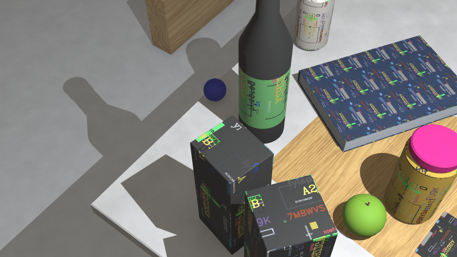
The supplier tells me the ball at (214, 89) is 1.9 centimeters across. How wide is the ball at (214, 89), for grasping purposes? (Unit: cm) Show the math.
Actual size = 1.9 cm (as stated)
There's nothing to calculate: the width is 1.9 cm.
